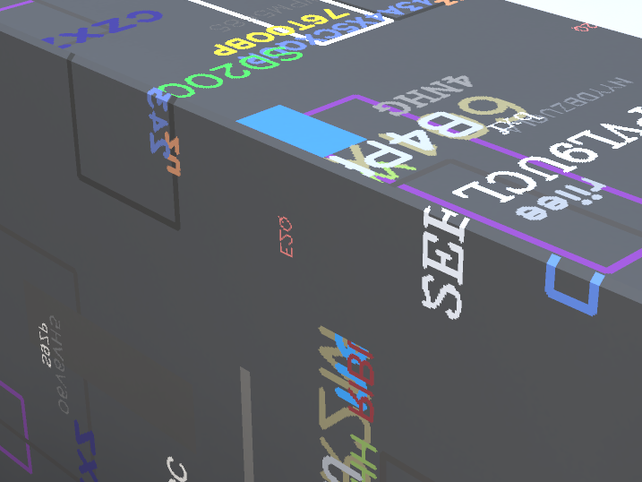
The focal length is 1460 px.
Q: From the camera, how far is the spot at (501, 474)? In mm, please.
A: about 162 mm
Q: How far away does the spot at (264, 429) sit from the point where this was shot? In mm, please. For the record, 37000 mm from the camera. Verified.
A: I think there's been a mix-up: it looks like 194 mm, not 37000 mm.
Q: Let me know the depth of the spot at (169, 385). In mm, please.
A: about 208 mm
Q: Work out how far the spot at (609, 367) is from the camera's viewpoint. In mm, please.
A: about 145 mm
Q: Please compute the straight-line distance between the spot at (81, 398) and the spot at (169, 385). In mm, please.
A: about 27 mm
